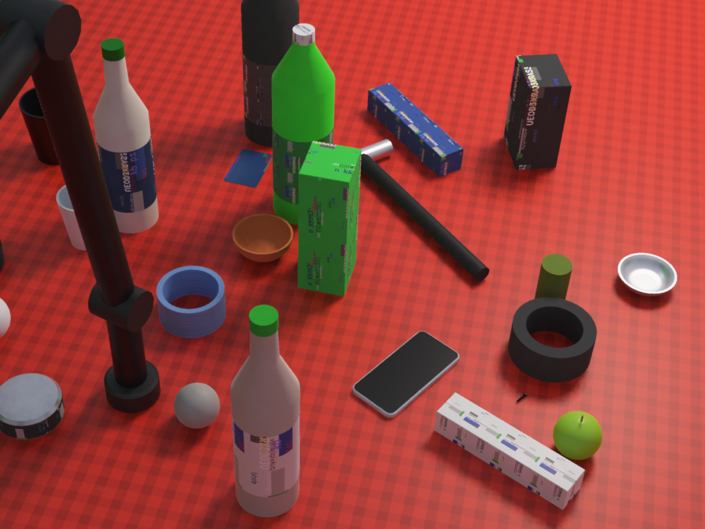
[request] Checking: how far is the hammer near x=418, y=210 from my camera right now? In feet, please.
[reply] Approximately 5.8 ft
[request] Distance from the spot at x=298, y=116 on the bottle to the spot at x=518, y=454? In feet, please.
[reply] Approximately 1.8 ft
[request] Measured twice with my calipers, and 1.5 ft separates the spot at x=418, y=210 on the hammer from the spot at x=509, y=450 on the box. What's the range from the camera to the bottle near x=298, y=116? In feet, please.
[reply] Approximately 5.3 ft
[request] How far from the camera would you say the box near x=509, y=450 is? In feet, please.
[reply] Approximately 4.6 ft
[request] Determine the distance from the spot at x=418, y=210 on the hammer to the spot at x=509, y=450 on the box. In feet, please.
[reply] 1.5 ft
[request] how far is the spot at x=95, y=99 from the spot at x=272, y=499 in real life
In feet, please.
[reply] Approximately 2.9 ft
